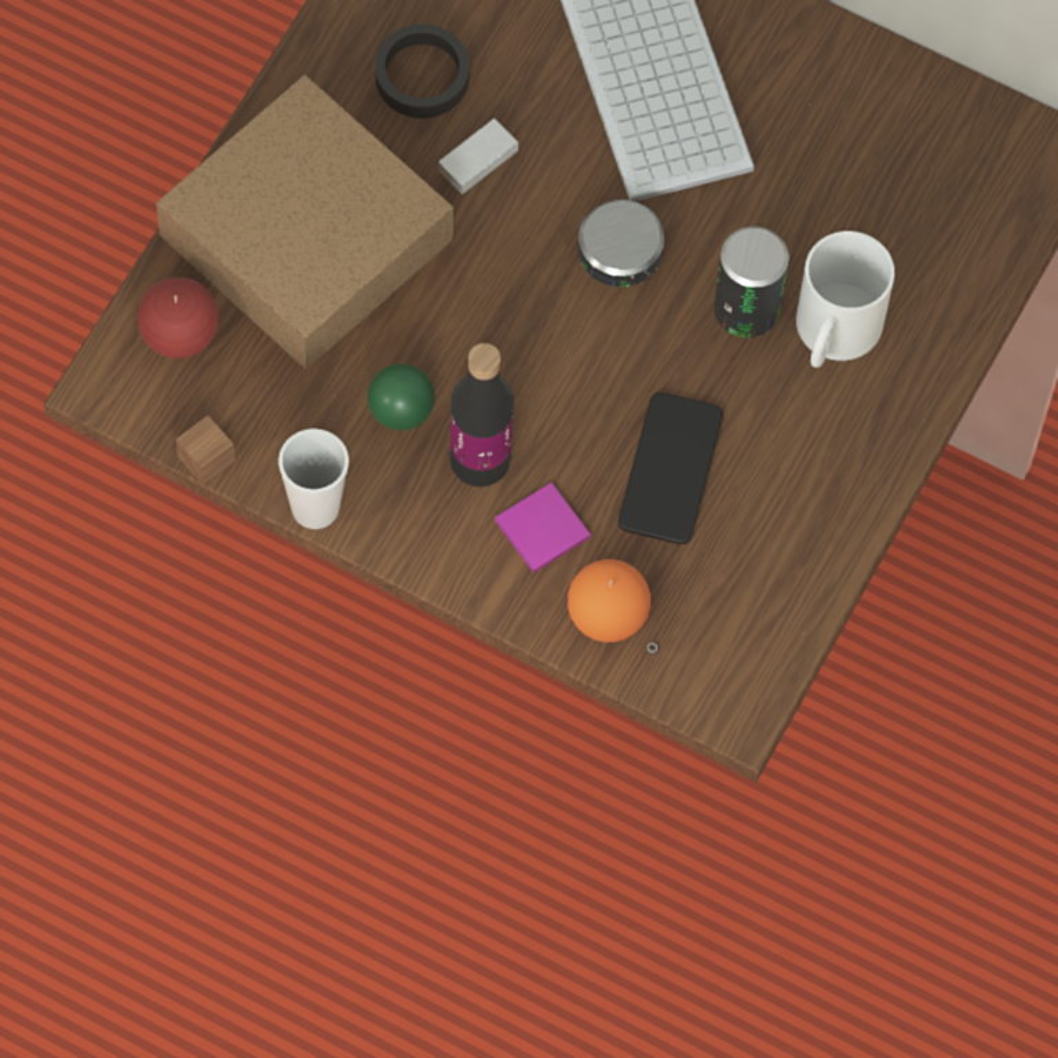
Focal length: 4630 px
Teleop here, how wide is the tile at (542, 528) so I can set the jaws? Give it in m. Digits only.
0.07
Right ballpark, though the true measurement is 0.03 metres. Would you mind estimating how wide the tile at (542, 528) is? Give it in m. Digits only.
0.03
